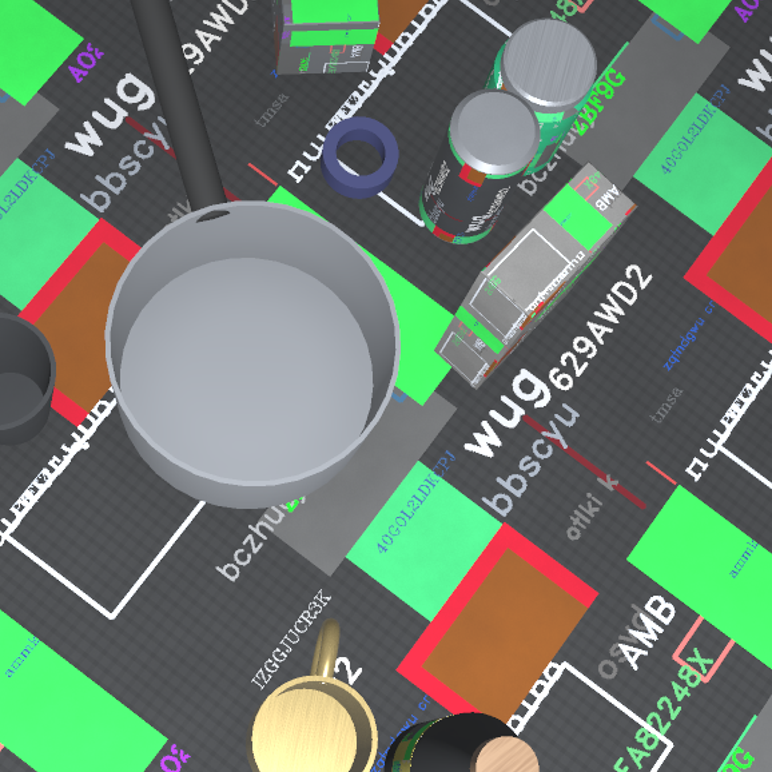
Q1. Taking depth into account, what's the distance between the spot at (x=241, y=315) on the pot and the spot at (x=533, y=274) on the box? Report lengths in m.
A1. 0.226

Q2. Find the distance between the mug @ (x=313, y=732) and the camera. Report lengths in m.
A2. 0.989

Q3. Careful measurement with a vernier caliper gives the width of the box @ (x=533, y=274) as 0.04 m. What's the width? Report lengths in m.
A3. 0.04

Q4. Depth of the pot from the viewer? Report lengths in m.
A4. 0.989

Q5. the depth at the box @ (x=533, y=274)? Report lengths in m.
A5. 0.847

